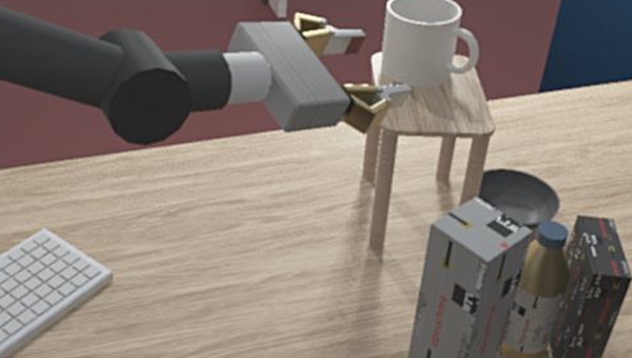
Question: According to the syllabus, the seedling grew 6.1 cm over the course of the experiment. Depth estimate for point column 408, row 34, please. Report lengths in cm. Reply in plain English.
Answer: Around 94.3 cm.

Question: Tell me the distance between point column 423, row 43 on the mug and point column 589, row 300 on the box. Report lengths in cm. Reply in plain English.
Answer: The distance is about 35.3 cm.

